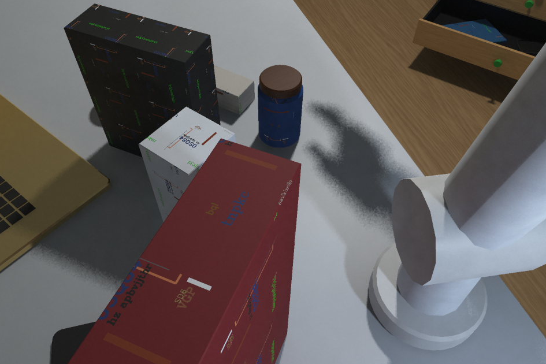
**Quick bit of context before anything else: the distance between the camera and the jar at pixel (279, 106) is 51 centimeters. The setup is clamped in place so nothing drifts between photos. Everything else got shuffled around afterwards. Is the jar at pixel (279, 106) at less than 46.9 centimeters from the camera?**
Nope

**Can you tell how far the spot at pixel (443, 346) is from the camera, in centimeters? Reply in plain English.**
40.5 centimeters.

